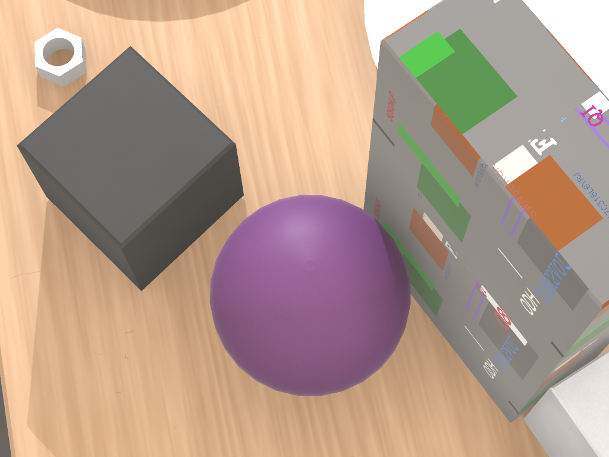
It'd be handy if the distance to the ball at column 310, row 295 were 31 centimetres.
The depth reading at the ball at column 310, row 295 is 43 centimetres.
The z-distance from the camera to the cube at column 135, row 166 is 46 centimetres.
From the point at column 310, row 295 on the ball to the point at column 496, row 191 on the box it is 10 centimetres.
